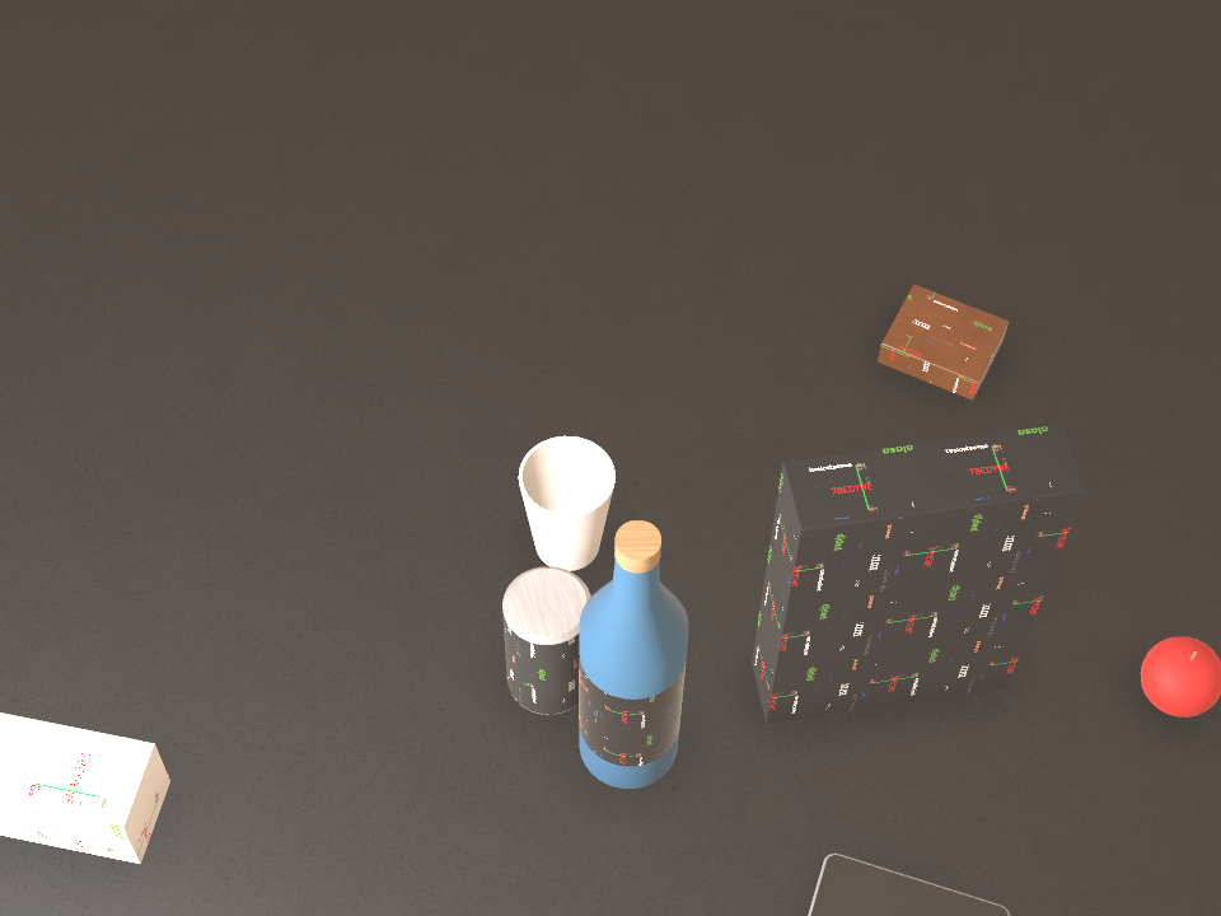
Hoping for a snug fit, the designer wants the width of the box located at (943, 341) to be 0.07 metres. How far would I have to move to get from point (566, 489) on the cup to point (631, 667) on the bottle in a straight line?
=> 0.29 metres
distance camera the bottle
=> 1.33 metres
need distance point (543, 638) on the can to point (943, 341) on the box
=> 0.49 metres
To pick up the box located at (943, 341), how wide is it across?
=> 0.09 metres
